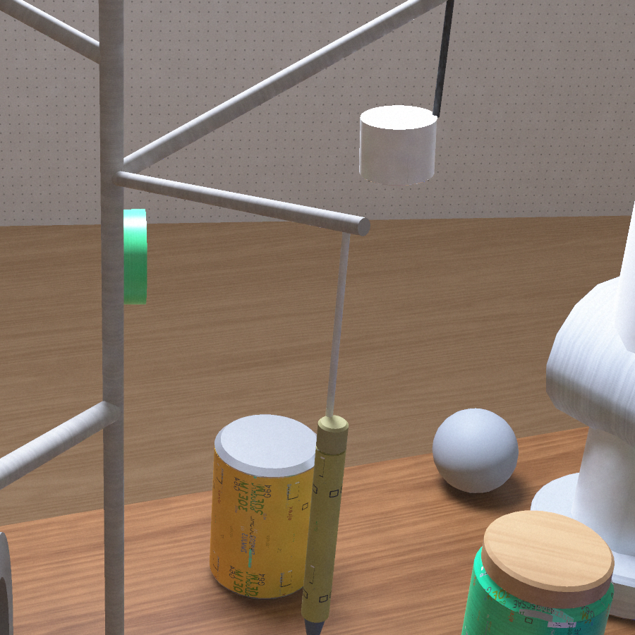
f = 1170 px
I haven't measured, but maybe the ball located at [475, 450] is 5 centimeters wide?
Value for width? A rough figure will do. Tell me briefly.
Something like 6 centimeters.
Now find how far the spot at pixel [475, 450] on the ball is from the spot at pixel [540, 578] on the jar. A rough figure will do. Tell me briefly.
About 28 centimeters.
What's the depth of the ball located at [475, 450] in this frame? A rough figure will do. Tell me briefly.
About 89 centimeters from the camera.
